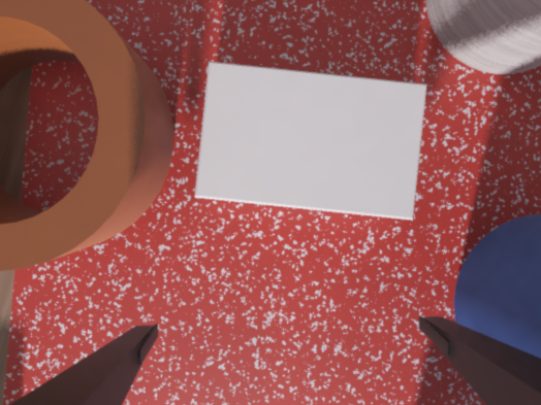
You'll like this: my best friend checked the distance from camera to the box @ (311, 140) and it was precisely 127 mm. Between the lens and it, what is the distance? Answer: Depth: 127 mm.
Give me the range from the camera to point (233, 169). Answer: Depth: 126 mm.
